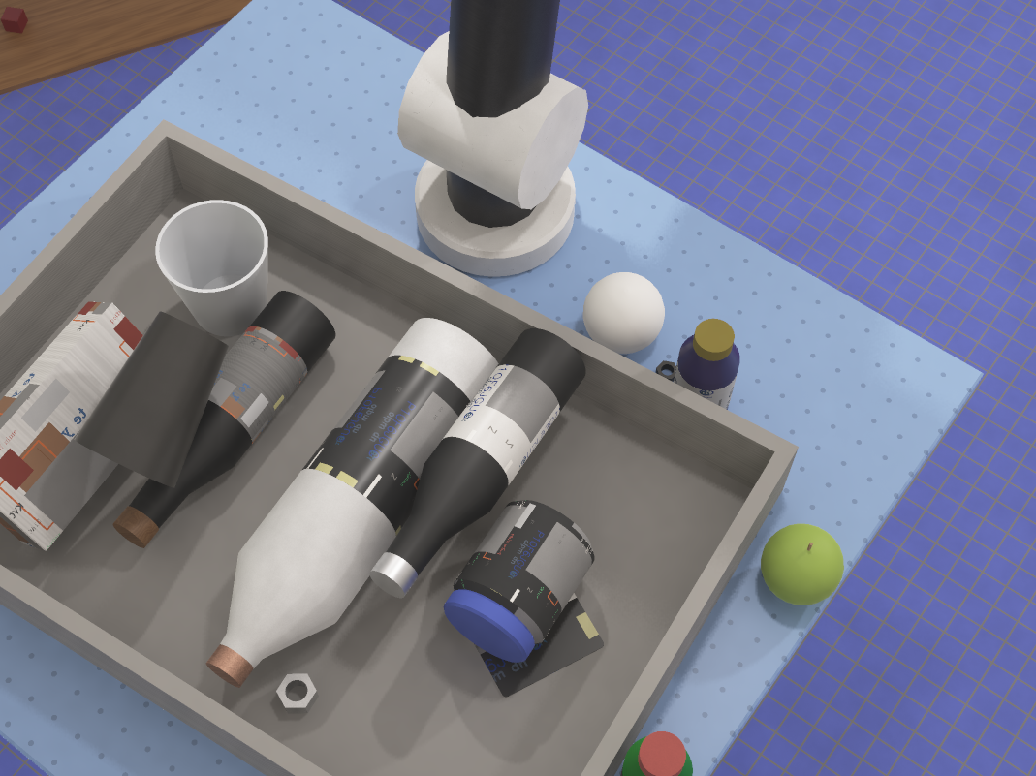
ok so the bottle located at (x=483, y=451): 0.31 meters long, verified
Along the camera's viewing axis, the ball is 1.54 meters out.
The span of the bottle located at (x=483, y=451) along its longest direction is 0.31 meters.
